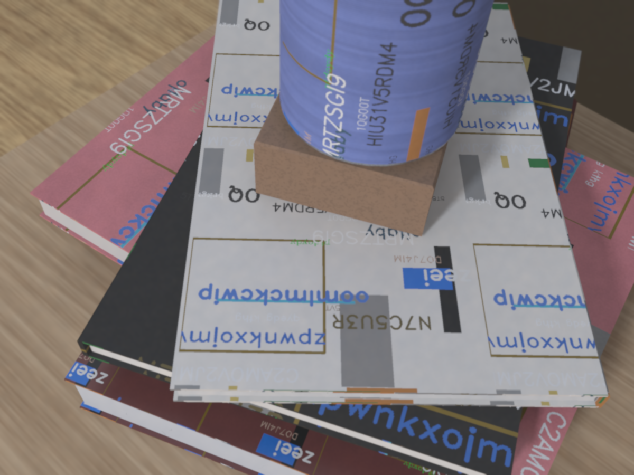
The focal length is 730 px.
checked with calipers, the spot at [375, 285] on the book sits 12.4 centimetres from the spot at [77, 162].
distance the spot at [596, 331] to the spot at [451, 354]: 5.9 centimetres
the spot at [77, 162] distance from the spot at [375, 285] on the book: 12.4 centimetres
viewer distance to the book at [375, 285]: 21.9 centimetres
